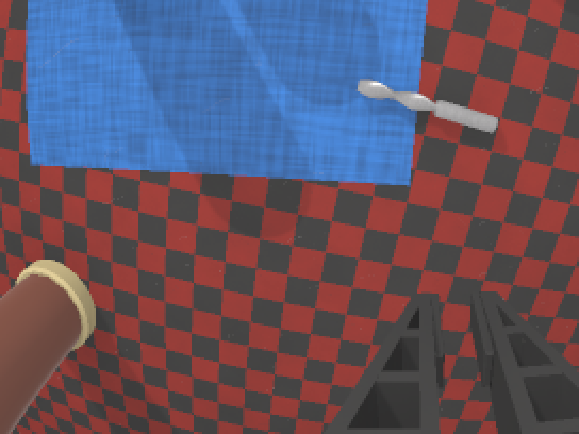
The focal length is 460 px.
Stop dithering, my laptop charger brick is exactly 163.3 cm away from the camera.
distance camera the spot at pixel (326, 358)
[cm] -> 39.8
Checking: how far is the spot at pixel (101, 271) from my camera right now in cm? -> 40.2
